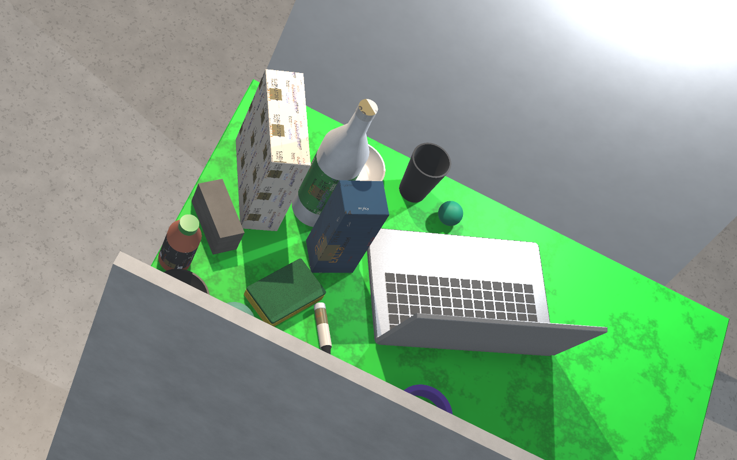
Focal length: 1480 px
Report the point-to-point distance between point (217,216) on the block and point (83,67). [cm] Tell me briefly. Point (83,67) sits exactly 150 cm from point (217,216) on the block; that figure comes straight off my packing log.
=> 150 cm, going by the figure you gave.
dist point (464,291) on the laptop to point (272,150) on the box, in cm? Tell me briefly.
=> I get 52 cm.
